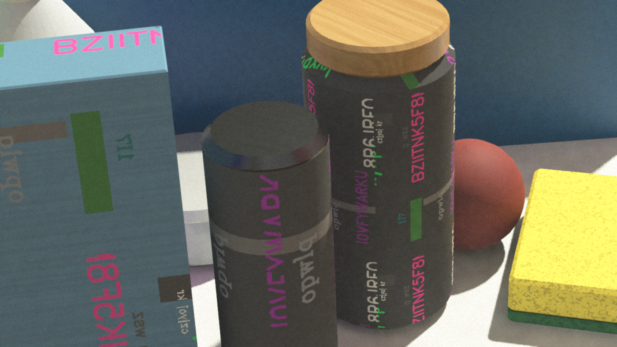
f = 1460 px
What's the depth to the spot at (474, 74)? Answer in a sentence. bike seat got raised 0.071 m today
The z-distance from the camera to the spot at (474, 74) is 0.813 m.
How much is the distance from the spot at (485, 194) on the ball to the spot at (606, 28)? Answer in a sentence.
Measured point to point, the spot at (485, 194) on the ball and the spot at (606, 28) are 0.145 m apart.
